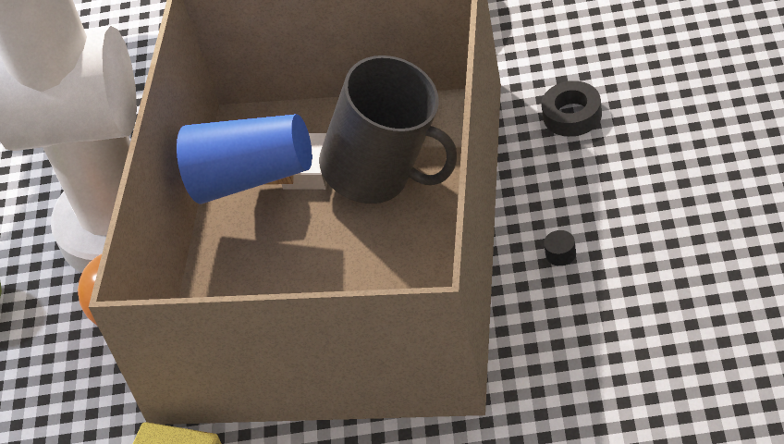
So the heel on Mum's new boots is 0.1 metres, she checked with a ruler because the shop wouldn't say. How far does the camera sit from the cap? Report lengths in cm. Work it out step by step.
Physical span ≈ 2.7 cm
Edges: (544, 250), (575, 246)
Apparent span = sqrt((575 - 544)^2 + (250 - 246)^2) = 31 px
Focal length ≈ 1570 px
Distance = focal length * physical span / apparent span = 1570 * 2.7 / 31 = 136.7 cm
